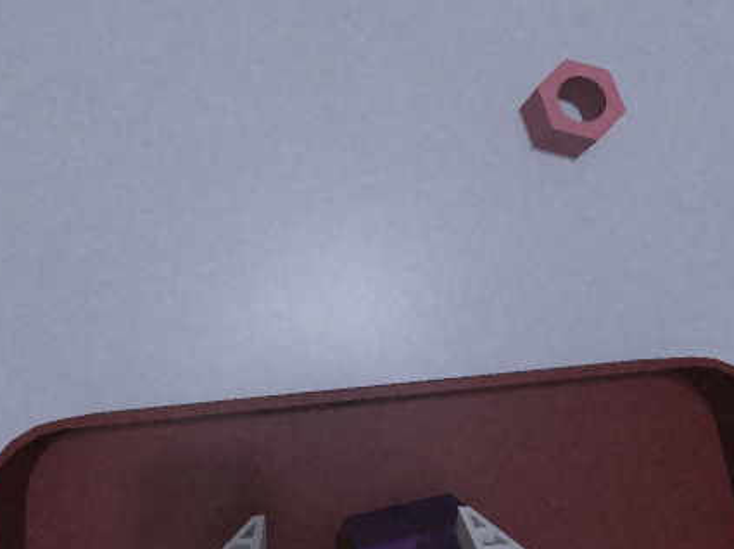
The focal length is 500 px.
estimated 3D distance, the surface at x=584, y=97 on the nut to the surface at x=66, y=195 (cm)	26
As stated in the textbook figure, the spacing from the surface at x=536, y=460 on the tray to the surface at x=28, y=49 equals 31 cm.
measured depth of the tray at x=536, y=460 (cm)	22
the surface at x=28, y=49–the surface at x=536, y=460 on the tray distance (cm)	31
